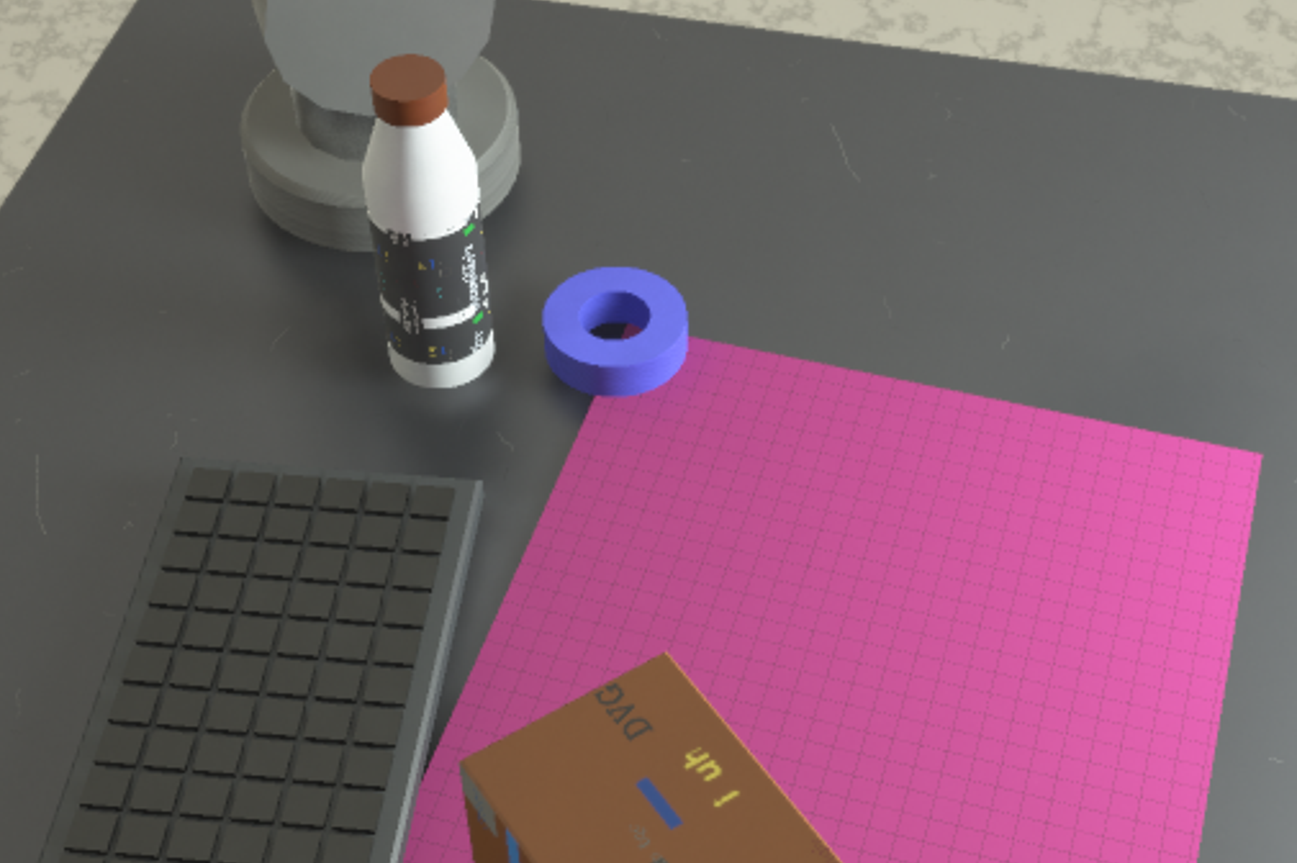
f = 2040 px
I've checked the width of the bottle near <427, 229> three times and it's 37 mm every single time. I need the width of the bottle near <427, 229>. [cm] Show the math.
True size = 3.7 cm (as stated)
There's nothing to calculate: the width is 3.7 cm.
